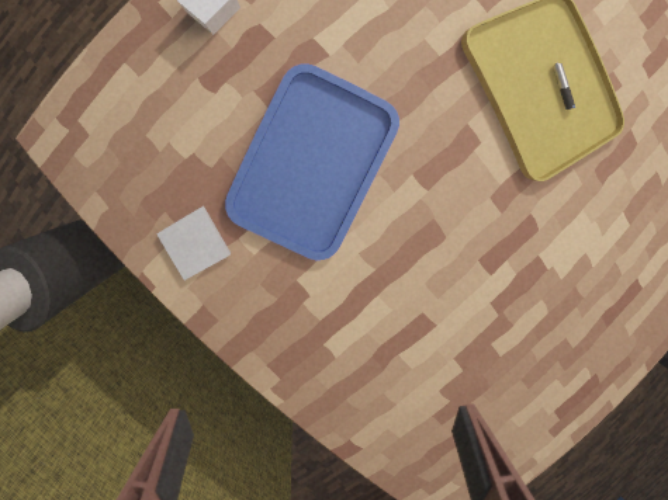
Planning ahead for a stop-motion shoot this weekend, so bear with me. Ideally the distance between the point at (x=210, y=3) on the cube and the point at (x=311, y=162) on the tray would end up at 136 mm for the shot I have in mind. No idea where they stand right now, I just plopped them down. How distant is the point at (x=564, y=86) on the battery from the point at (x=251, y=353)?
The point at (x=564, y=86) on the battery and the point at (x=251, y=353) are 386 mm apart.
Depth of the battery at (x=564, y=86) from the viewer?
Seen from the camera, the battery at (x=564, y=86) lies at a depth of 328 mm.
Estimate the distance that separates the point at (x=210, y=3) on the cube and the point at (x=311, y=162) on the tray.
A straight line from the point at (x=210, y=3) on the cube to the point at (x=311, y=162) on the tray would be 155 mm long.
